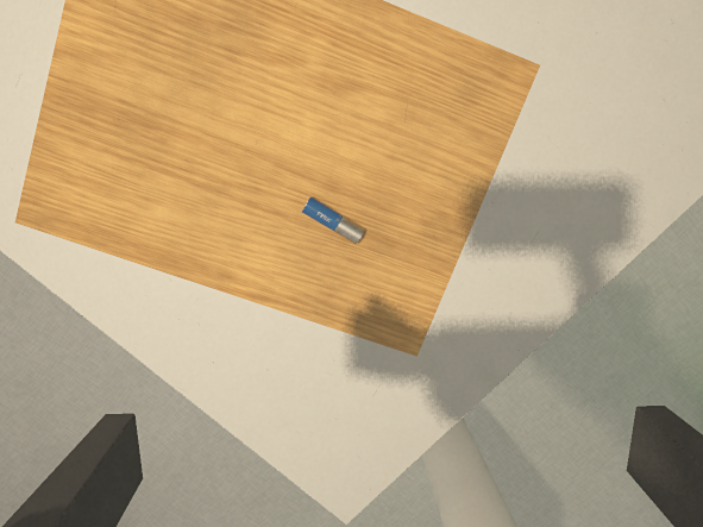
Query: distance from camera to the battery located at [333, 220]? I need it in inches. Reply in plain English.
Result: Seen from the camera, the battery located at [333, 220] lies at a depth of 16 inches.
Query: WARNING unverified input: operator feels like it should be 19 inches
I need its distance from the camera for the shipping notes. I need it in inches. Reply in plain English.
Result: The battery located at [333, 220] sits 16 inches from the camera.
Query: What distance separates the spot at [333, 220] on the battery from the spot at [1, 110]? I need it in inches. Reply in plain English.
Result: From the spot at [333, 220] on the battery to the spot at [1, 110] it is 10 inches.
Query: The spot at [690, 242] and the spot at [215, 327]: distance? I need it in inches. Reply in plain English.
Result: The distance from the spot at [690, 242] to the spot at [215, 327] is 57 inches.
